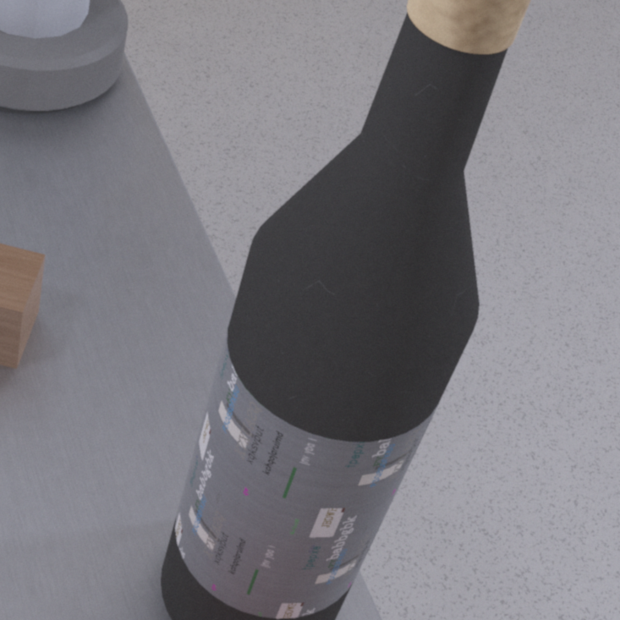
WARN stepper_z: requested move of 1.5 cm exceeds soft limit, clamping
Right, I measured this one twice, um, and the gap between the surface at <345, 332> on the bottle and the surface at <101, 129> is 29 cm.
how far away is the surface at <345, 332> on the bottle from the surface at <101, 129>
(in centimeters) 29 cm
